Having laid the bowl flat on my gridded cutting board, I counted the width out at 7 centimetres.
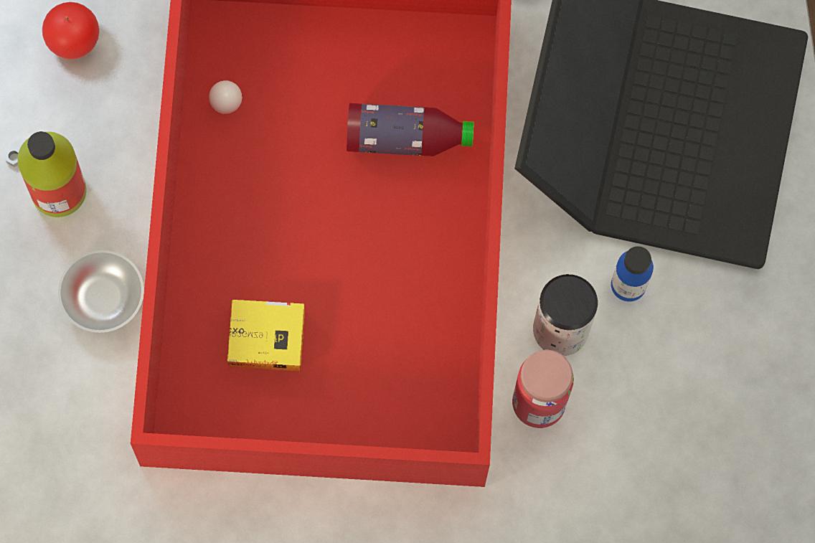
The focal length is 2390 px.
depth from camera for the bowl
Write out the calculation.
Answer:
Real size ≈ 7.0 cm (as stated)
Edges: (71, 320), (130, 261)
Size in the image = √((130 − 71)² + (320 − 261)²) = 83 px
Distance from the camera = focal length × real size ÷ size in the image = 2390 × 7.0 ÷ 83 = 201.6 cm
